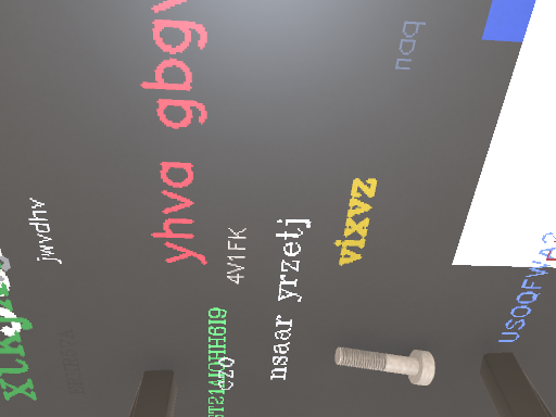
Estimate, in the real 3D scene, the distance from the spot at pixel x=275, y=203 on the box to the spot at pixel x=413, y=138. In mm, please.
28 mm.
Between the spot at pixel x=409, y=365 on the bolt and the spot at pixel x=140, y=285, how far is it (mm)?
61 mm.
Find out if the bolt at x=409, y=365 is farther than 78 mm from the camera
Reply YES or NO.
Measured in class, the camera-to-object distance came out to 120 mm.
YES.
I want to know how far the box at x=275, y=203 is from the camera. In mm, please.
101 mm.
